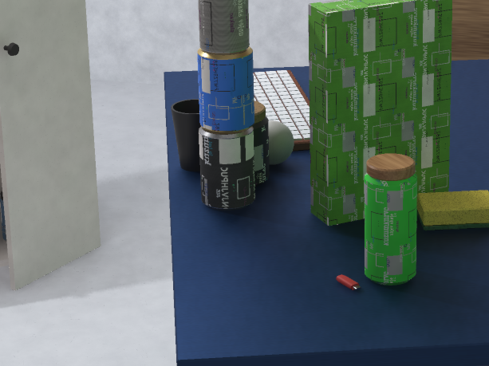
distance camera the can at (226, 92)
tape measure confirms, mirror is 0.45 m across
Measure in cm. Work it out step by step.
Actual span ≈ 10.8 cm
Edges: (225, 55), (227, 133)
Apparent span = √((227 − 225)² + (133 − 55)²) = 78 px
Focal length ≈ 1660 px
Depth = focal length × actual span ÷ apparent span = 1660 × 10.8 ÷ 78 = 229.8 cm
